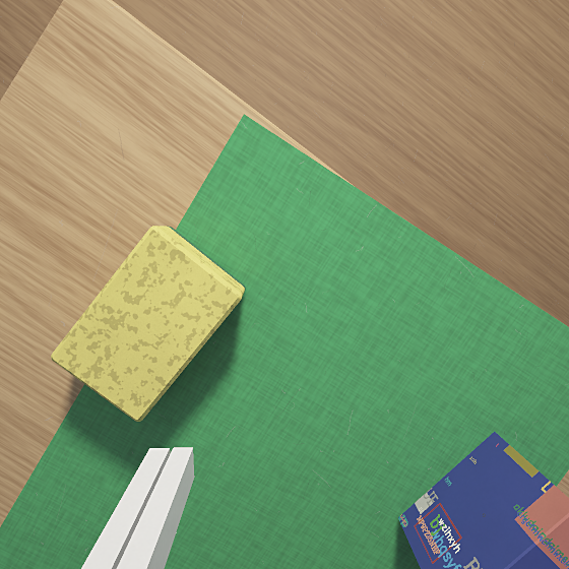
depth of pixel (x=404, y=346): 9.7 in
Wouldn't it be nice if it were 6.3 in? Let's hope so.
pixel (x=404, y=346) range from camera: 9.7 in
